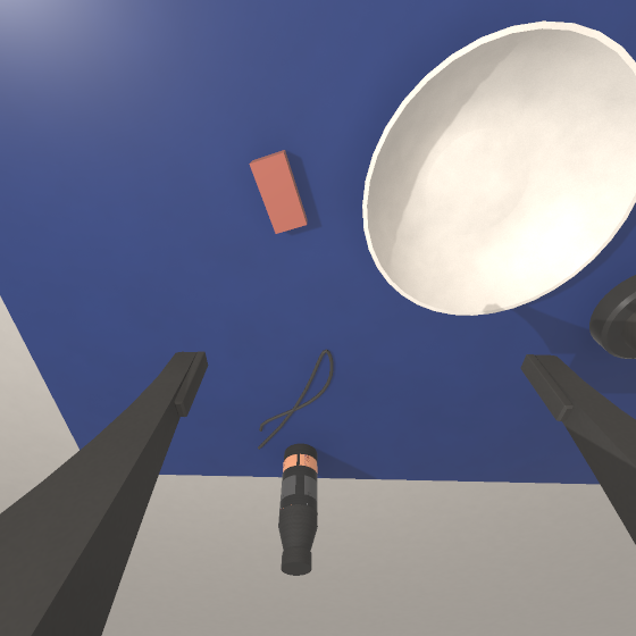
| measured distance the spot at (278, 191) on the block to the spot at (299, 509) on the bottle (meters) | 0.31 |
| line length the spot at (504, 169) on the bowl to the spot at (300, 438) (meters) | 0.35 |
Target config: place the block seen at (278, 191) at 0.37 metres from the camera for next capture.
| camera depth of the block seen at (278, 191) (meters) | 0.26 |
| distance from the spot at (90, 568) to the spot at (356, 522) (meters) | 2.21 |
